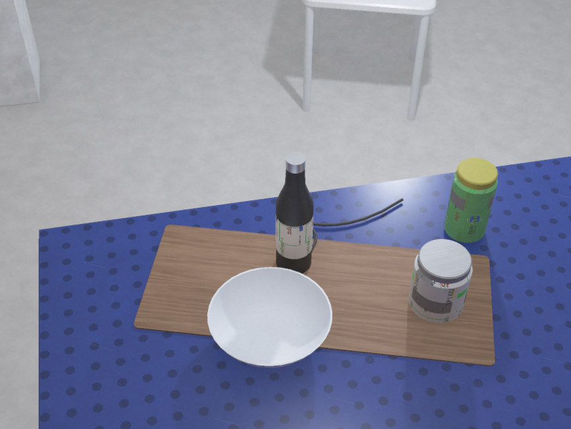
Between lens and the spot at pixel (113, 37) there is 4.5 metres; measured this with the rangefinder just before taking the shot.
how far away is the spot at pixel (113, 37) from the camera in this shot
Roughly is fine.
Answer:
4.5 metres from the camera.
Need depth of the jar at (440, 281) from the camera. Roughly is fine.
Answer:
That's 1.7 metres.
